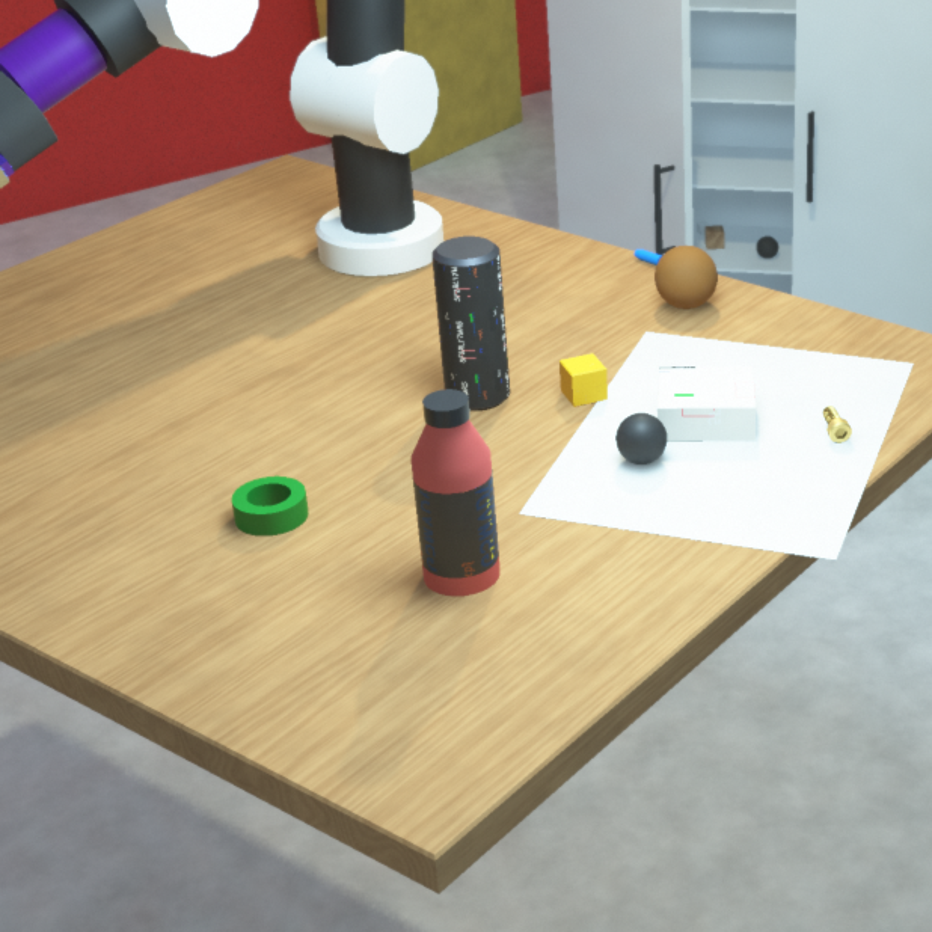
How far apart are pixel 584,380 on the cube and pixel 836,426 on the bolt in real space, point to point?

The segment joining pixel 584,380 on the cube and pixel 836,426 on the bolt has a length of 0.7 feet.

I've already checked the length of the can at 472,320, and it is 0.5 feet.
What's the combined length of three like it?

That comes to 1.5 feet.

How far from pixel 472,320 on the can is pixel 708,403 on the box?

A straight line from pixel 708,403 on the box to pixel 472,320 on the can would be 0.7 feet long.

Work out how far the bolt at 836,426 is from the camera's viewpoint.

Relative to the camera, the bolt at 836,426 sits at a depth of 4.9 feet.

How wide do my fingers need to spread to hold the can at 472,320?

The true width of the can at 472,320 is 0.2 feet.

